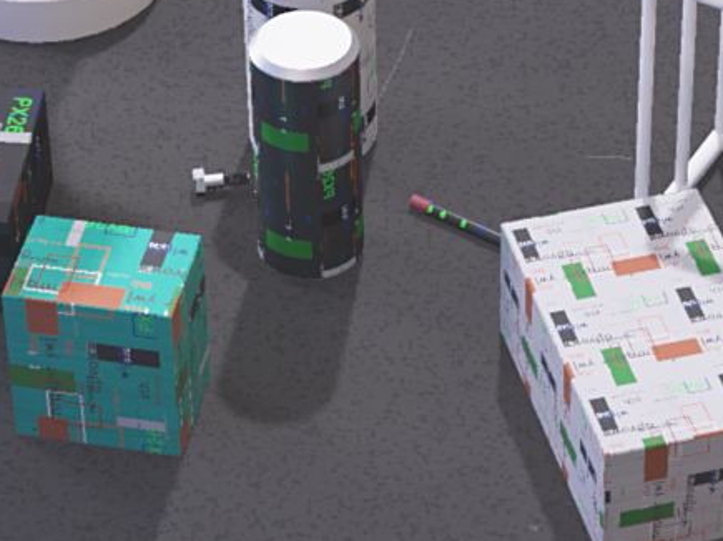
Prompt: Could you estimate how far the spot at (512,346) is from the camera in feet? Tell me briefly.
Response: Somewhere near 5.8ft.

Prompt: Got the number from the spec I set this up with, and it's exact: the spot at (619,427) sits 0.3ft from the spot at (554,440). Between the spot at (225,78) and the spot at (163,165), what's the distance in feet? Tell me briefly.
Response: 0.3ft

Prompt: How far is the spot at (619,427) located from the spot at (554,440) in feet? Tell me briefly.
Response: It comes to 0.3ft.

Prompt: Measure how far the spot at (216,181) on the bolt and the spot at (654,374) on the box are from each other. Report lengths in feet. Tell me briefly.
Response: It comes to 1.1ft.

